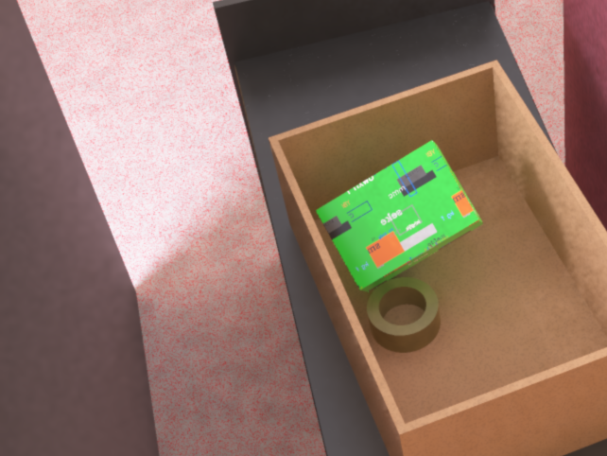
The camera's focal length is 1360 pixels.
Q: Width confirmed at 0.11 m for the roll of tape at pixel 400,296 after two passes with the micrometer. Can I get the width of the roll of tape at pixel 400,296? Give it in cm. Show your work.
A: True size: about 11.0 cm (given)
There's nothing to calculate: the width is 11.0 cm.
